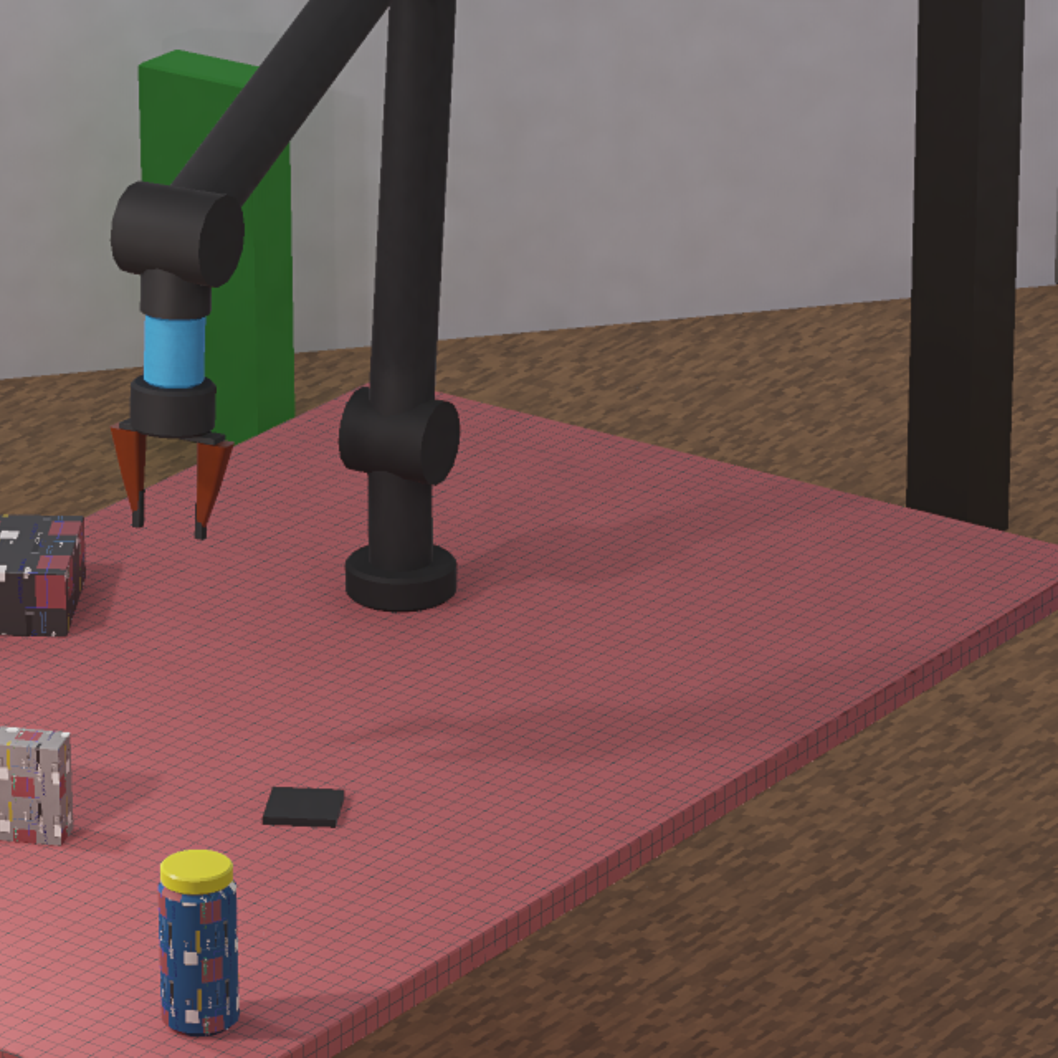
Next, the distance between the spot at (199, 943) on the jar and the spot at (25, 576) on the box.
0.88m
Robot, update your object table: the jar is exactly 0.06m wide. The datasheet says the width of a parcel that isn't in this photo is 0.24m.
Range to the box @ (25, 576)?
5.13m
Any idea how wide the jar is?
0.06m
